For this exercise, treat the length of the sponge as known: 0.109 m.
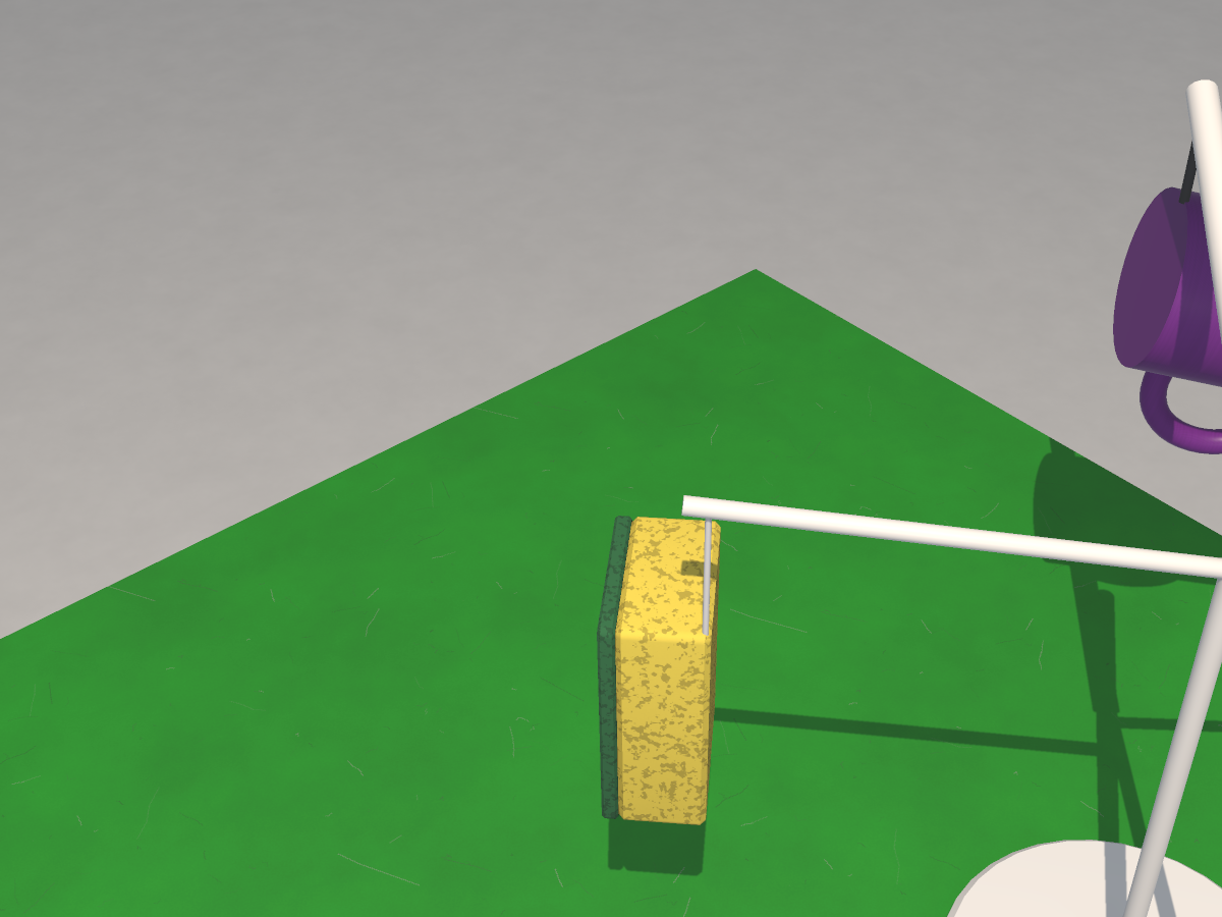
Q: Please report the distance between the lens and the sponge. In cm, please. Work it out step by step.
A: Physical size ≈ 10.9 cm (as stated)
Edge pixels: (651, 820), (660, 517)
Size in the image = √((660 − 651)² + (820 − 517)²) = 303 px
Focal length ≈ 1690 px
Distance from the camera = focal length × physical size / size in the image = 1690 × 10.9 / 303 = 60.8 cm
